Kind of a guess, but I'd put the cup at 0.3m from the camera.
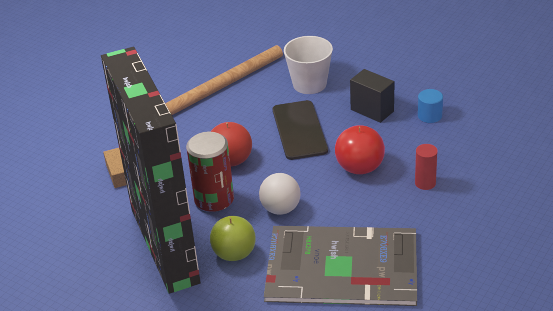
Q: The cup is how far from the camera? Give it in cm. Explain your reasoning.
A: Real size ~ 7.9 cm
Edges: (286, 60), (329, 68)
Size in the image = sqrt((329 - 286)**2 + (68 - 60)**2) = 44 px
Focal length ~ 1050 px
Distance = focal length * real size / size in the image = 1050 * 7.9 / 44 = 188.5 cm
